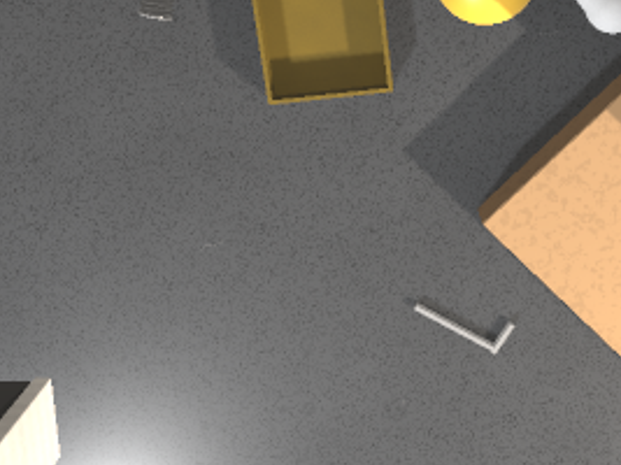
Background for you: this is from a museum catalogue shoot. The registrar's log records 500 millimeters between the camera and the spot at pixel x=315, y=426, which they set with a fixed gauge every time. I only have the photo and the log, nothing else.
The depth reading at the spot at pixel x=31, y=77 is 445 millimeters.
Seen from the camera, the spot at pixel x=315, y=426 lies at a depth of 500 millimeters.
